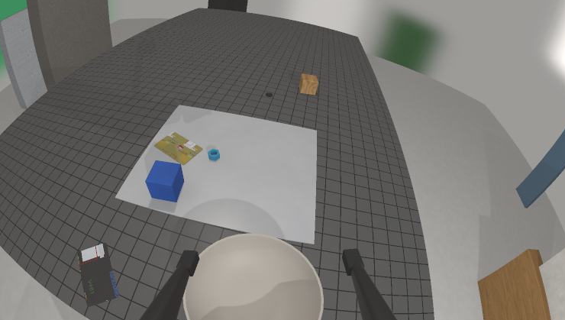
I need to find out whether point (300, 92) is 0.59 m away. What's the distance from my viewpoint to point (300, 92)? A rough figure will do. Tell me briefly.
Roughly 0.65 m from the viewpoint.
